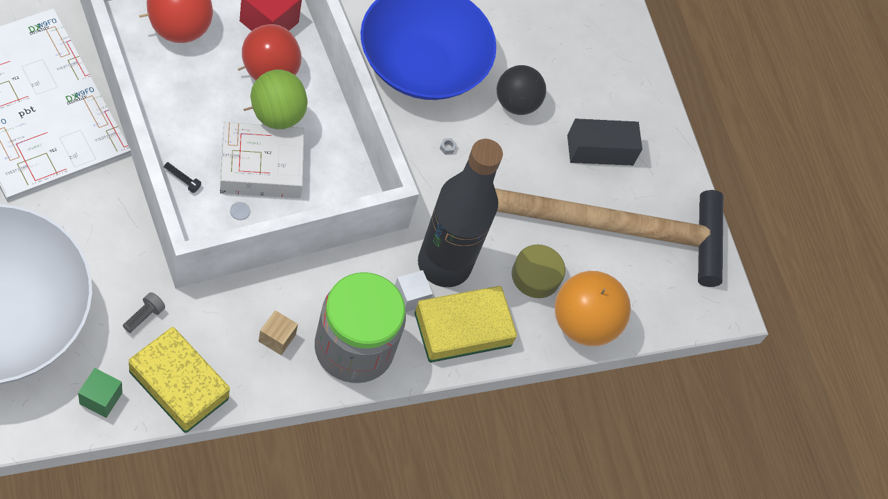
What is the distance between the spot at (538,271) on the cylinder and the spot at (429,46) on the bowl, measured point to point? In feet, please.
1ft.

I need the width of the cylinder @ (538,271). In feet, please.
0.2ft.

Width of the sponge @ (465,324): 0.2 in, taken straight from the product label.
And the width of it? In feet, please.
Roughly 0.2ft. The 0.2 in figure must have the wrong number or unit.

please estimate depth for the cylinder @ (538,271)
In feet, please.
5.1ft.

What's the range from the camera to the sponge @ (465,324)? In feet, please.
4.9ft.

